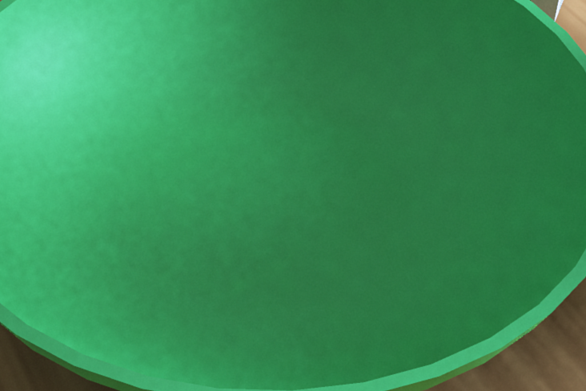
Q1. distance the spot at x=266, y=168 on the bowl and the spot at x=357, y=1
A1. 5.6 centimetres

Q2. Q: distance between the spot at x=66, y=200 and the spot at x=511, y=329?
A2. 12 centimetres

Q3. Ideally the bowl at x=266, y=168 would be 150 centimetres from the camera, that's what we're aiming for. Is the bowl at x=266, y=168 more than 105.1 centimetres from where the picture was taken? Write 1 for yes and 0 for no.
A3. 0

